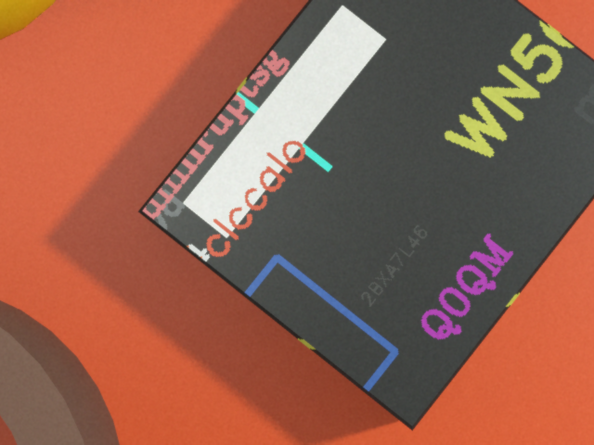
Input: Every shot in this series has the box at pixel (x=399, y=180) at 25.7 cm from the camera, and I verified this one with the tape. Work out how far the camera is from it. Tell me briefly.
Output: 25.7 cm, as you mentioned.
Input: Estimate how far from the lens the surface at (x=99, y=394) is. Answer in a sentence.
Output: It's 27.5 cm away.
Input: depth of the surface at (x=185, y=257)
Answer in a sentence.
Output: It's 28 cm away.
